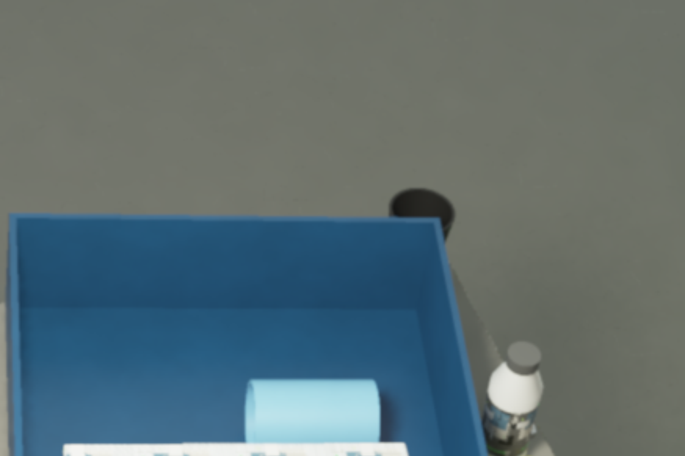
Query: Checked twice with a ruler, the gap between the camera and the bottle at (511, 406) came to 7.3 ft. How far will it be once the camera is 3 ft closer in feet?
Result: 4.3
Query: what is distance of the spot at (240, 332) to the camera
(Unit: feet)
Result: 7.8
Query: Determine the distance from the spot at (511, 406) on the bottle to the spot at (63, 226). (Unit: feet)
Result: 1.5
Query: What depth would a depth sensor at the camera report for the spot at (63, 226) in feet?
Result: 7.5
